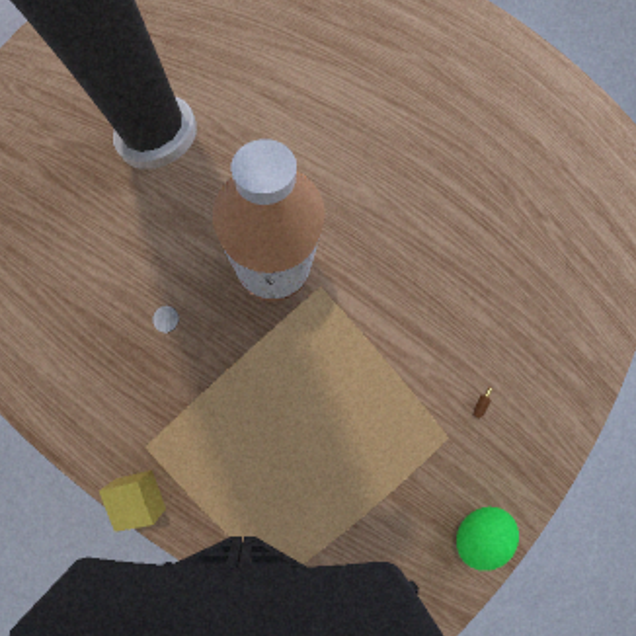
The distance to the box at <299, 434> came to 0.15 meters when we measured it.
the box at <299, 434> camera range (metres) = 0.15
